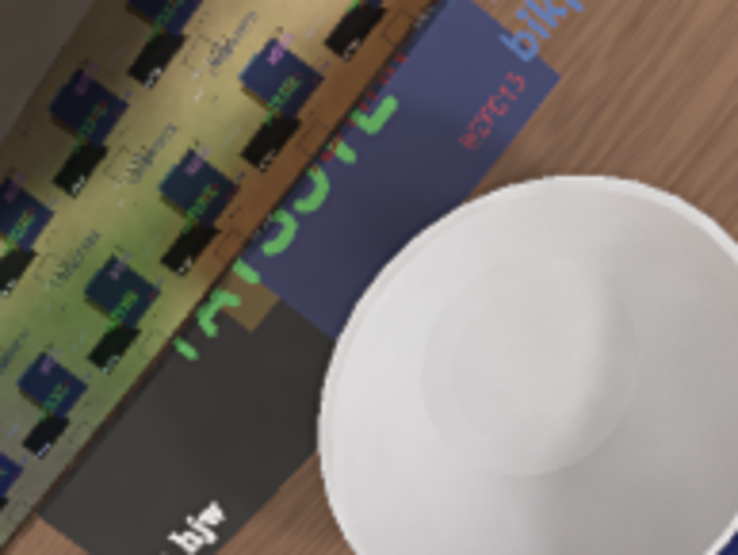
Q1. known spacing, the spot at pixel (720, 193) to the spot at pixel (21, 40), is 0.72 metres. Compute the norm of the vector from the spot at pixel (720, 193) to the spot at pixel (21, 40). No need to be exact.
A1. 0.72 metres

